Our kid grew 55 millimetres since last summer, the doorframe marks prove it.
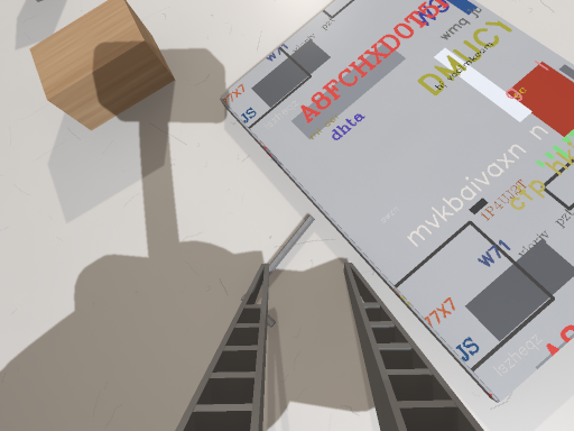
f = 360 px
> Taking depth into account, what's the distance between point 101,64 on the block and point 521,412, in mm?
around 240 millimetres
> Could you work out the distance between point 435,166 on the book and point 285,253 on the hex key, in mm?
around 77 millimetres
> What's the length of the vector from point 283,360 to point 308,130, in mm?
around 106 millimetres
